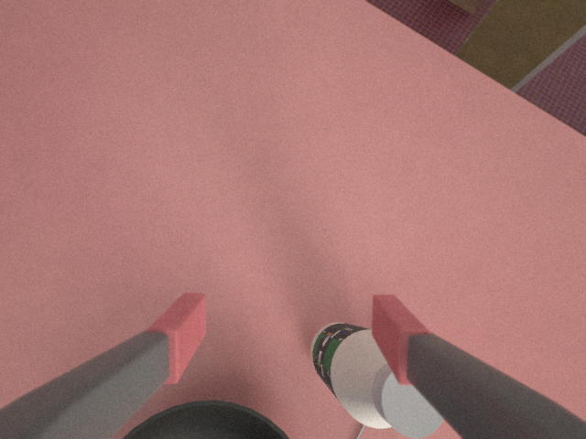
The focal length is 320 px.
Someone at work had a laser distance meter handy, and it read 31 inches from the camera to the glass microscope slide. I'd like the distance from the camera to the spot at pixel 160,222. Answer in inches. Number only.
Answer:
11.7
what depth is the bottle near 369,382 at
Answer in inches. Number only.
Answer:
6.3
